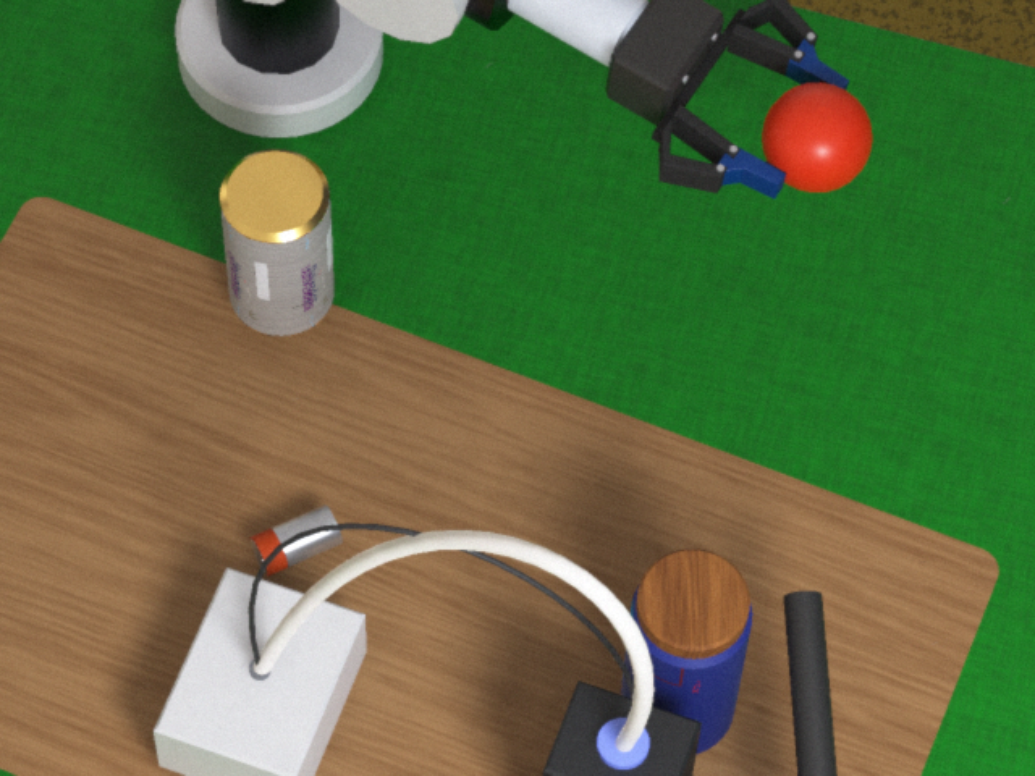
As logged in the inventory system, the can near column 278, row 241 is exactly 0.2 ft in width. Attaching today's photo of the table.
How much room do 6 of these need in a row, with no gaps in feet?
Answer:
Going by the figure you gave, it's 1.2 ft.
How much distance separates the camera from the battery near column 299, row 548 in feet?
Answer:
The camera is 6.6 ft from the battery near column 299, row 548.
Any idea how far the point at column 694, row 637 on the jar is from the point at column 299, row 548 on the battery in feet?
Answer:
It comes to 0.9 ft.
